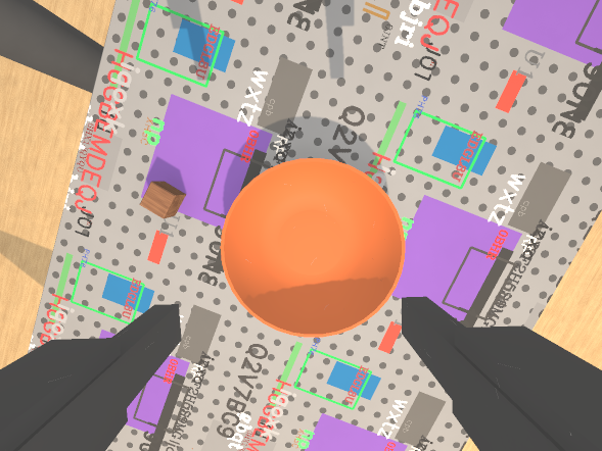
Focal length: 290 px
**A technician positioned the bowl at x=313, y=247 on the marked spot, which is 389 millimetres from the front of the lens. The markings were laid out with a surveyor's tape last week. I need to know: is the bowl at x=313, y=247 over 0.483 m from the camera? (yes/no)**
No.

